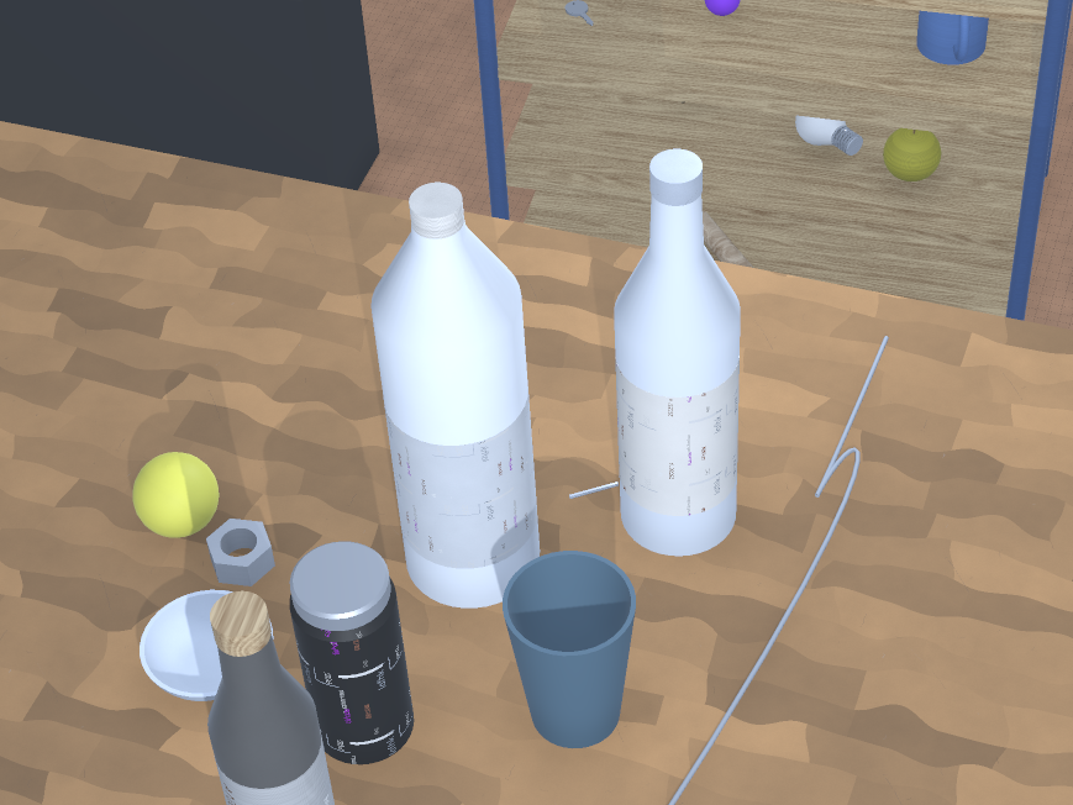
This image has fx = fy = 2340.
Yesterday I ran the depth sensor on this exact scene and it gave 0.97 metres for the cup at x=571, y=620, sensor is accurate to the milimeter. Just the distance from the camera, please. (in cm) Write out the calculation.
Distance from the camera = 97.0 cm (from the question)
No estimate is needed, so the answer is 97.0 cm.
